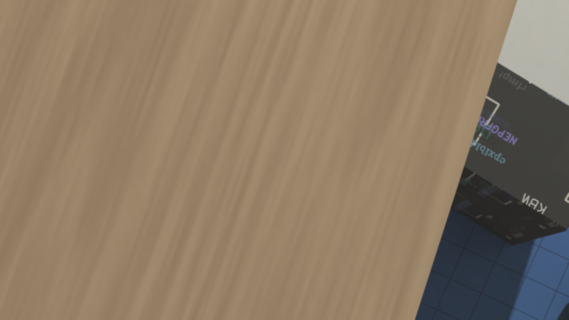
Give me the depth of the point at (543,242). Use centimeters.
84.5
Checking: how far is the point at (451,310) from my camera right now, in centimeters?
84
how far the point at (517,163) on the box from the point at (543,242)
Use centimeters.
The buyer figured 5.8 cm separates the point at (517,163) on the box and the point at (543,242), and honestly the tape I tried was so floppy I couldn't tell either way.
17.4
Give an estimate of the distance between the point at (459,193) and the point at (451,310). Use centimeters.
10.4
